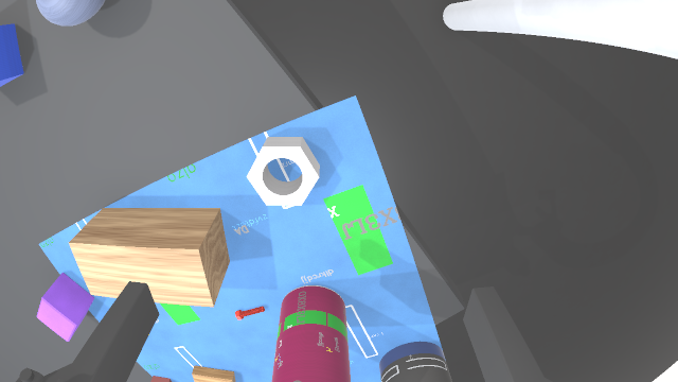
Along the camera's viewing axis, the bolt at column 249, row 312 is 10.9 inches out.
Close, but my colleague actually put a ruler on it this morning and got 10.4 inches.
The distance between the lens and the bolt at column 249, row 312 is 10.4 inches.
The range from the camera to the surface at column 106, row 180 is 8.5 inches.
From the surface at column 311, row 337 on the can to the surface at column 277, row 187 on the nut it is 3.8 inches.
